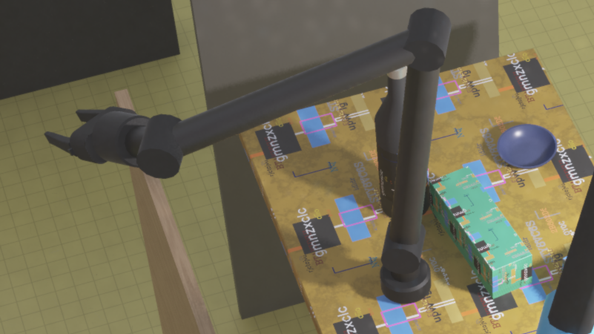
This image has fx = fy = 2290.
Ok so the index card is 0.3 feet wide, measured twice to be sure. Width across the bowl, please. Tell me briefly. 0.3 feet, roughly.
